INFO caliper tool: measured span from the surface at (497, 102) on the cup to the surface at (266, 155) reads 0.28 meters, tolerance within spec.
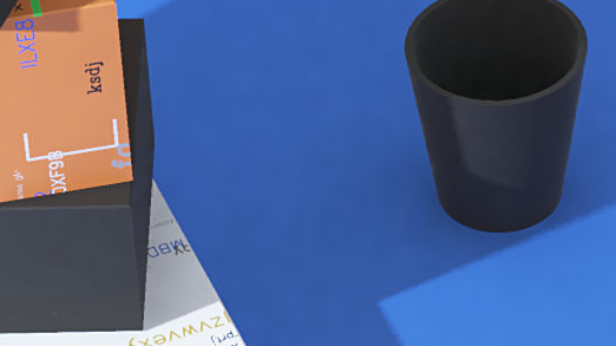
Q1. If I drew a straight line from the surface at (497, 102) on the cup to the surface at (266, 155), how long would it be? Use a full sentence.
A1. From the surface at (497, 102) on the cup to the surface at (266, 155) it is 0.28 meters.

